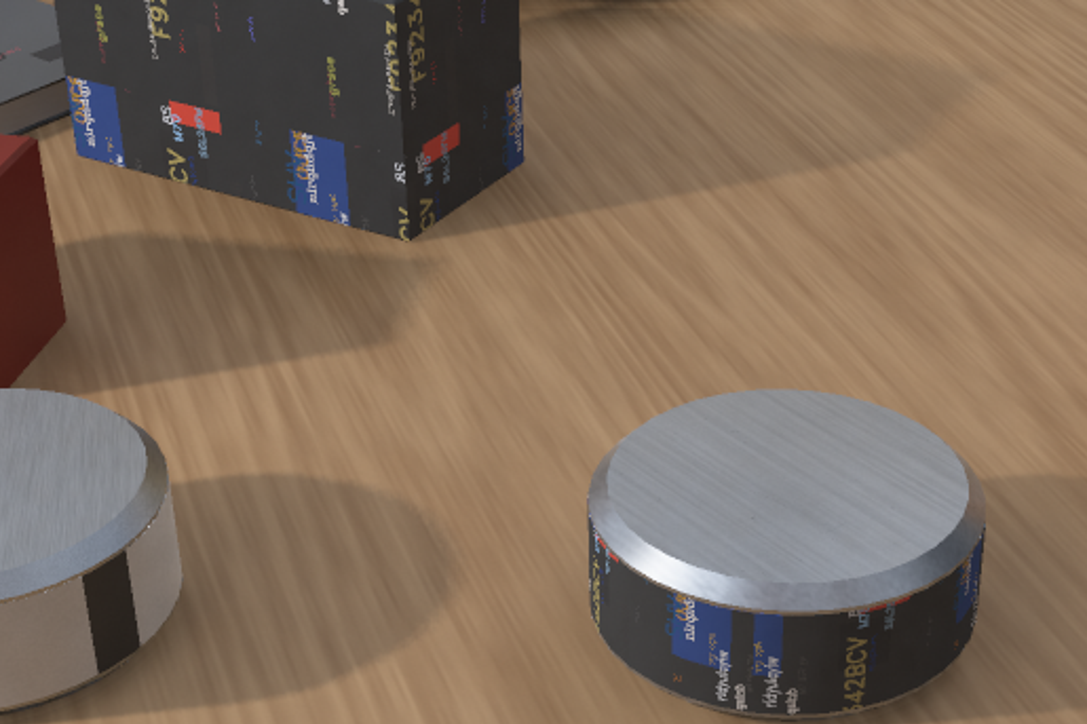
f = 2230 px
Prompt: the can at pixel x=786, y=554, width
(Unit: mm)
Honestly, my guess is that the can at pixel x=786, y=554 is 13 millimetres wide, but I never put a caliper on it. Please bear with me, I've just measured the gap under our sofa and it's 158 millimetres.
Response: 82

